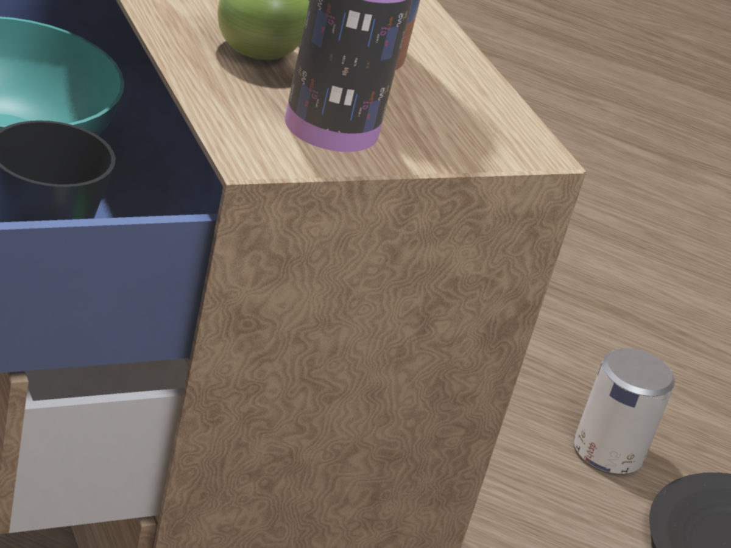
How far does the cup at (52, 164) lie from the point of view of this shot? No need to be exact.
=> The camera is separated from the cup at (52, 164) by 127 cm.
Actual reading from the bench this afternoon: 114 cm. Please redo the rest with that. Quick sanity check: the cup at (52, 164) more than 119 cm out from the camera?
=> No.
